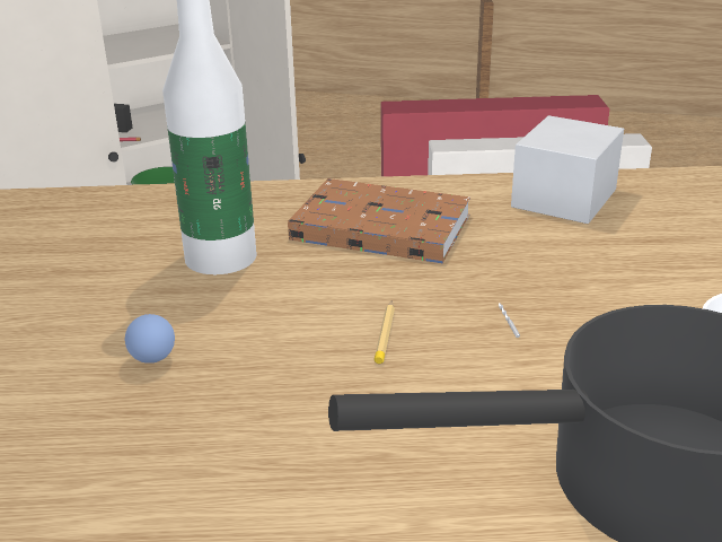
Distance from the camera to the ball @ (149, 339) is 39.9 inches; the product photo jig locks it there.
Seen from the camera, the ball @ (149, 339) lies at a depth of 39.9 inches.
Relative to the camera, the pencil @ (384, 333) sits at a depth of 42.3 inches.
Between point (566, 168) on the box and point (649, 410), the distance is 18.5 inches.
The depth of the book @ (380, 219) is 50.9 inches.
